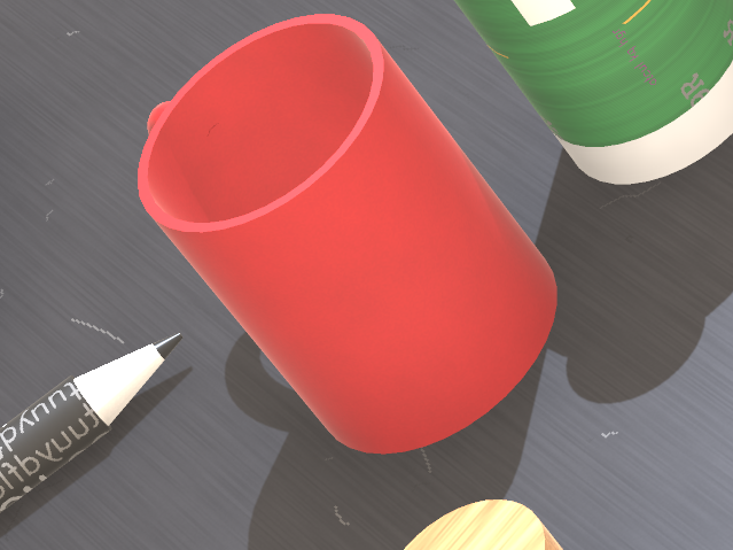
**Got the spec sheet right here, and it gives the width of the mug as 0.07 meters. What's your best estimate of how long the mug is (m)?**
0.11 meters.

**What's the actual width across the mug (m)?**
0.07 meters wide.

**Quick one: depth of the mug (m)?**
1.23 meters.

